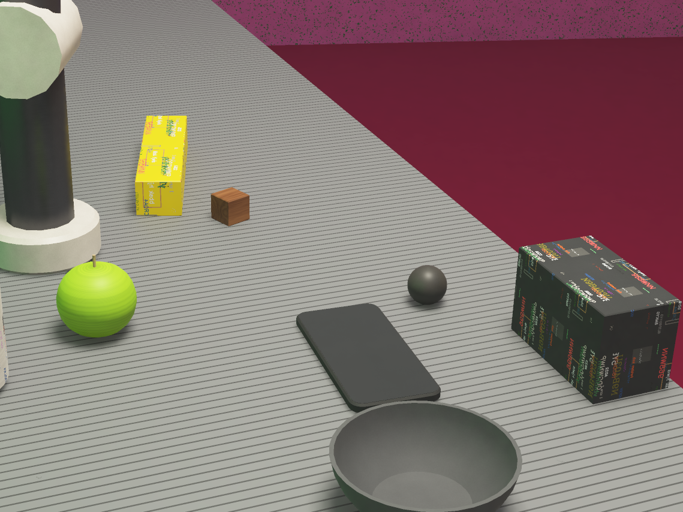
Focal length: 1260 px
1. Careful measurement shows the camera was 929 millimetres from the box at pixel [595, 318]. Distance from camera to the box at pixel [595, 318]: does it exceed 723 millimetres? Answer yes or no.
Yes.
